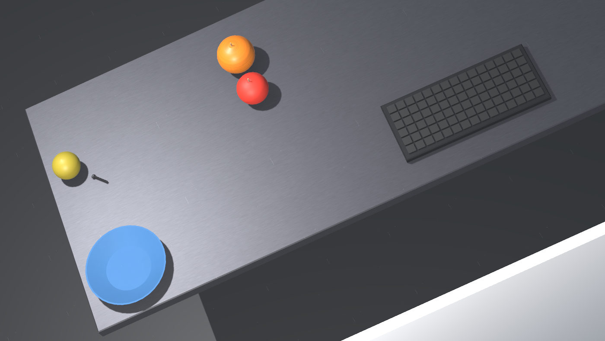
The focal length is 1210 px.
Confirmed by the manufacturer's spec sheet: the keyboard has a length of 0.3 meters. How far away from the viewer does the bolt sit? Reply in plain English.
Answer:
It's 2.4 meters away.
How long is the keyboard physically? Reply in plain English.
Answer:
0.3 meters, as you mentioned.
